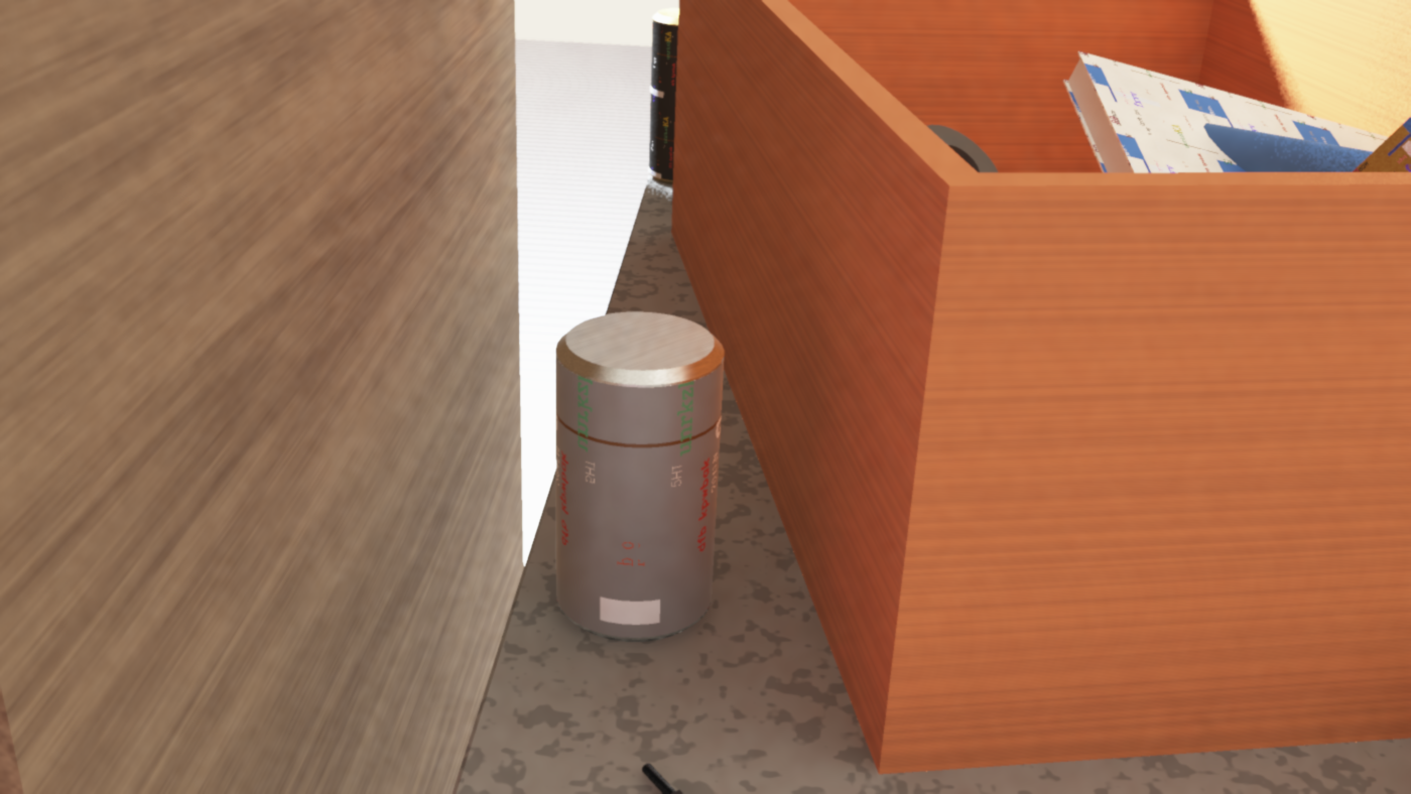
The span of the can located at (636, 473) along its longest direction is 5.2 inches.
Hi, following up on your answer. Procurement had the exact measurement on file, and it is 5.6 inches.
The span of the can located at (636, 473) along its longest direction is 5.6 inches.
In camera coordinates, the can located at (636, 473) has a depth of 22.6 inches.
